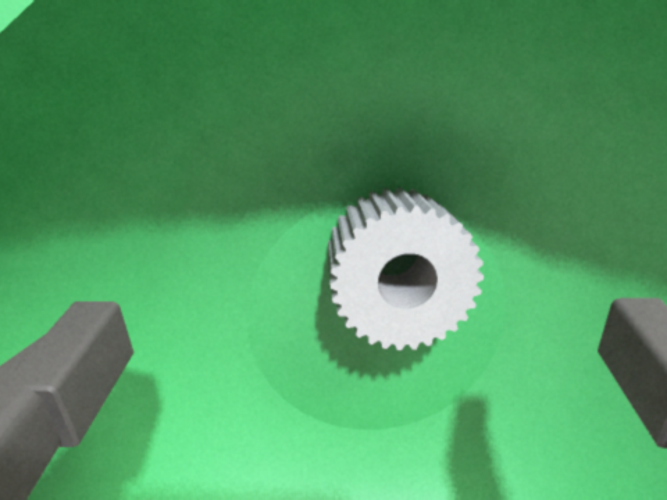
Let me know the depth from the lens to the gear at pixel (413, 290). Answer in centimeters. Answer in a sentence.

The distance from the camera to the gear at pixel (413, 290) is 12.7 cm.

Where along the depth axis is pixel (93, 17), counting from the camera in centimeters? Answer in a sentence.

Relative to the camera, pixel (93, 17) sits at a depth of 6.9 cm.

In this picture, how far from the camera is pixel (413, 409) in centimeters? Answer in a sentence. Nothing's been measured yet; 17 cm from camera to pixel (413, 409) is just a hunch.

The camera sees pixel (413, 409) at a depth of 15.5 cm.

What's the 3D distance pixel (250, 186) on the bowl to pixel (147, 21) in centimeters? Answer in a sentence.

The segment joining pixel (250, 186) on the bowl and pixel (147, 21) has a length of 5.4 cm.

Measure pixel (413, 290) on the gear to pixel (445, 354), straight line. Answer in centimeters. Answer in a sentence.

The segment joining pixel (413, 290) on the gear and pixel (445, 354) has a length of 3.4 cm.

